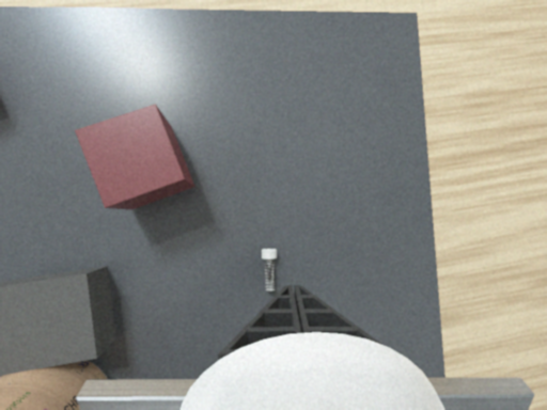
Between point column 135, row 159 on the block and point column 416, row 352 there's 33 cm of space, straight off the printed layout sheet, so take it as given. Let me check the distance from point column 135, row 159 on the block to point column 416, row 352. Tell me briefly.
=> It comes to 33 cm.
